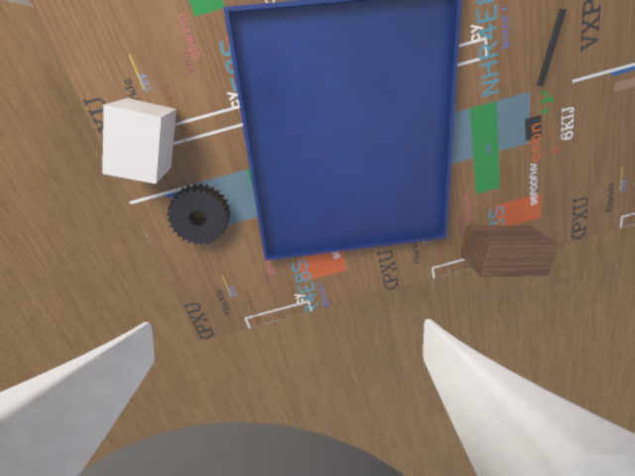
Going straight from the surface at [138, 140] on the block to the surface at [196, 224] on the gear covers 9 cm.
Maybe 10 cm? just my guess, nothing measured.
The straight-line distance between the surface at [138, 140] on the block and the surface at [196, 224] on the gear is 9 cm.
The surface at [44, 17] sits 29 cm from the camera.
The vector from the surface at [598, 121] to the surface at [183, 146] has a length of 39 cm.
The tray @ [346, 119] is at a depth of 34 cm.
